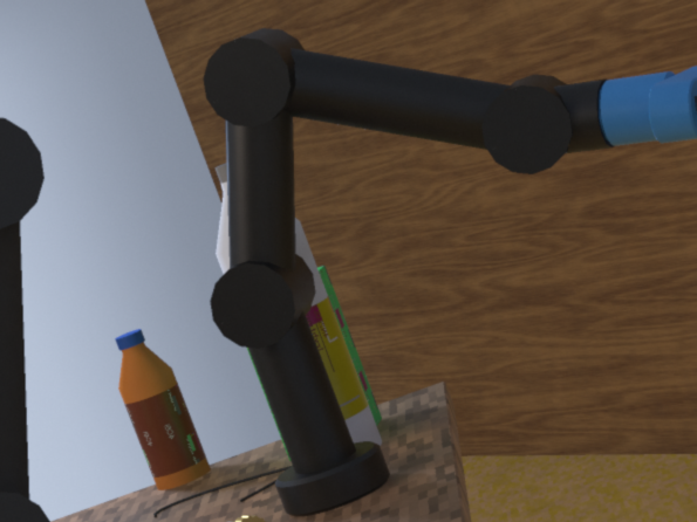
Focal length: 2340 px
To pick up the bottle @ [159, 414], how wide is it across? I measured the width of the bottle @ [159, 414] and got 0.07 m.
0.07 m
